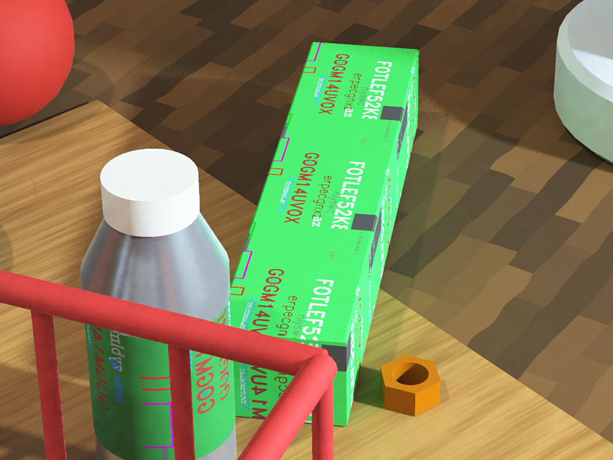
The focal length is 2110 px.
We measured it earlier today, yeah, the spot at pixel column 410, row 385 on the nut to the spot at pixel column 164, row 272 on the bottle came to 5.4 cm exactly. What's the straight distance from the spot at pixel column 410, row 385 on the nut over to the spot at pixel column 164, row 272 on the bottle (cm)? The answer is 5.4 centimeters.
